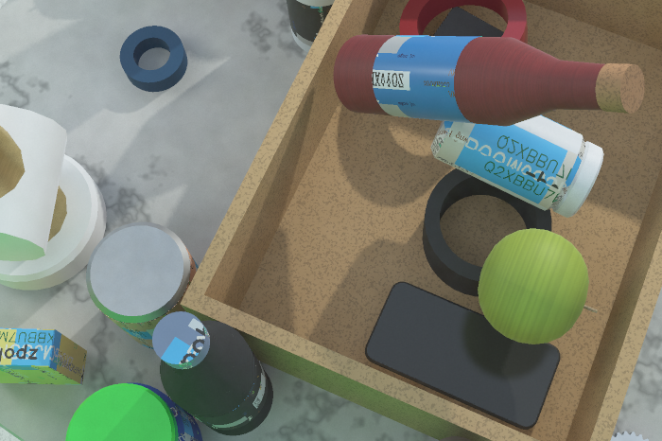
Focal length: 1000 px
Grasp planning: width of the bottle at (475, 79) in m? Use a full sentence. The width across the bottle at (475, 79) works out to 0.058 m.
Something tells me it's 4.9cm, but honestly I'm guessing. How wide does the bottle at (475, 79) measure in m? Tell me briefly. Width-wise, the bottle at (475, 79) comes in at 0.058 m.
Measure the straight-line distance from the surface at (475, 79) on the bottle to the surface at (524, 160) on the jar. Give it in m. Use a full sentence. Measured point to point, the surface at (475, 79) on the bottle and the surface at (524, 160) on the jar are 0.101 m apart.
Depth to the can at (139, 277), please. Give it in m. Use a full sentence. The camera is separated from the can at (139, 277) by 0.702 m.
